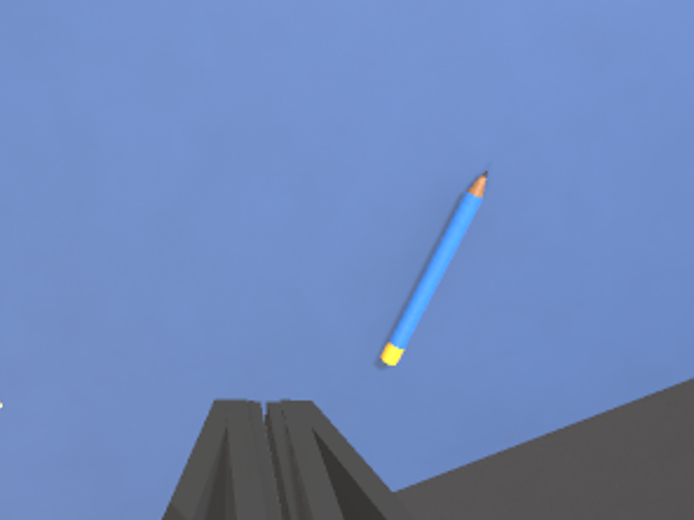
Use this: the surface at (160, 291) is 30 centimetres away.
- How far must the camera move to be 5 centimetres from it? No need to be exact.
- 25 centimetres
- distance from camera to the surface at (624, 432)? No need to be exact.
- 112 centimetres
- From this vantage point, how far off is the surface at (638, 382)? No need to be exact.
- 36 centimetres
